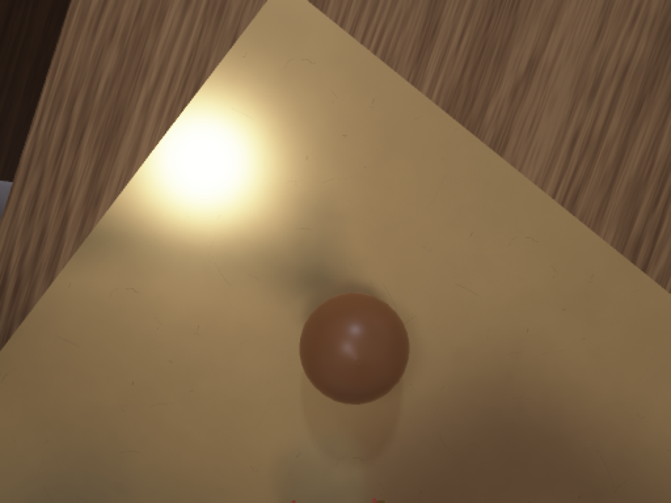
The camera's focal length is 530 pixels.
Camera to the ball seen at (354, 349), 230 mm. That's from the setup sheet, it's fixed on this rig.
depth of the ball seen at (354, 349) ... 230 mm
